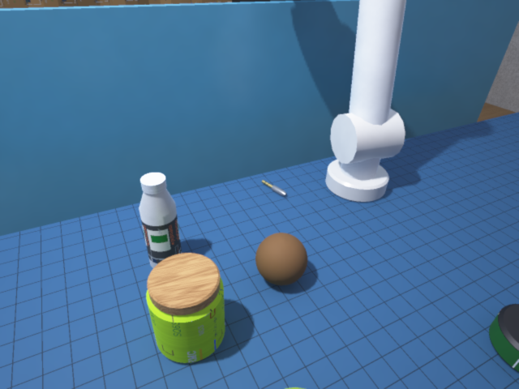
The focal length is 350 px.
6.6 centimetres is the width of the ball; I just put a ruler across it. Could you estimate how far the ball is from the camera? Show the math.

True size = 6.6 cm (from the question)
Edges: (255, 258), (306, 258)
Apparent size = 306 - 255 = 51 px
Distance = focal length × true size / apparent size = 350 × 6.6 / 51 = 45.3 cm
